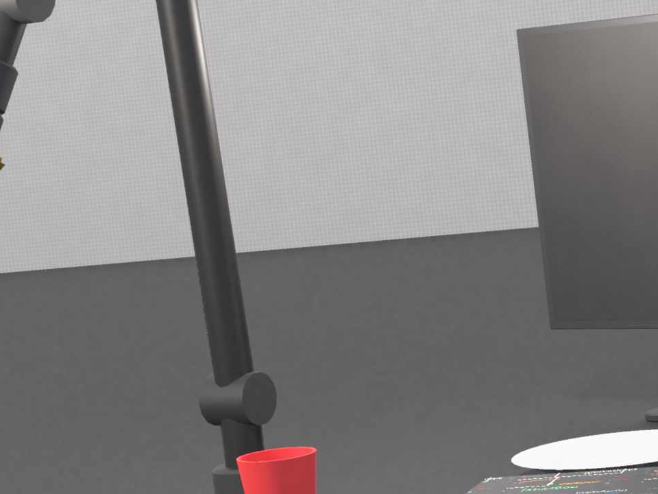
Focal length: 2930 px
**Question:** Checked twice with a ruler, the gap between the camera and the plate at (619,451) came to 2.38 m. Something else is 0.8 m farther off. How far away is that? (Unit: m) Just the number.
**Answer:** 3.18

